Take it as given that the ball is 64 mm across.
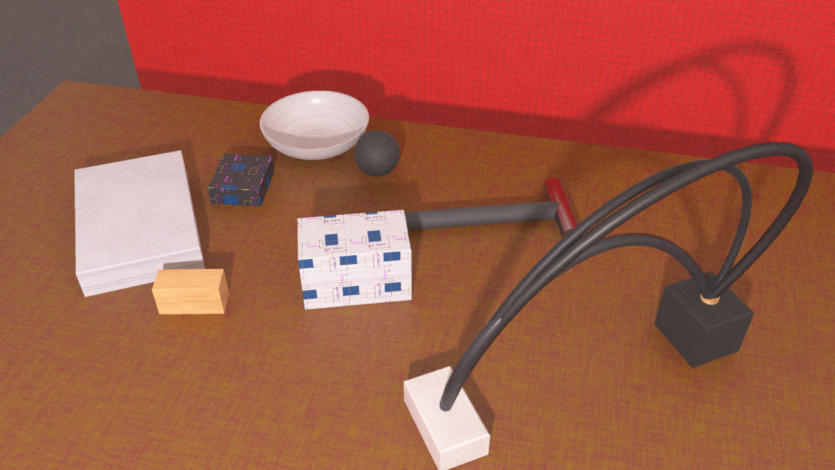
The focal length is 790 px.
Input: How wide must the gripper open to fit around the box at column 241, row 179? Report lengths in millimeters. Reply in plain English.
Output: 79 mm wide.
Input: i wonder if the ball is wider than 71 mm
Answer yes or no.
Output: No
